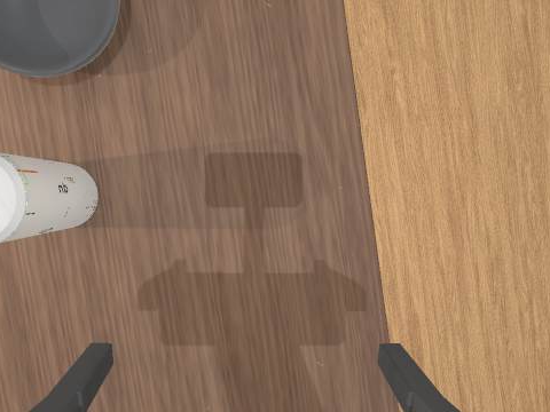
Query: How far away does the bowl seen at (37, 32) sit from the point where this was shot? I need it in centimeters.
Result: Approximately 32.1 centimeters.
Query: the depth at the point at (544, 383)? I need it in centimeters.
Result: Approximately 141 centimeters.
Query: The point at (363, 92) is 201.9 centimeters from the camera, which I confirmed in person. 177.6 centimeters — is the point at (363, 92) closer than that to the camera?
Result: No.
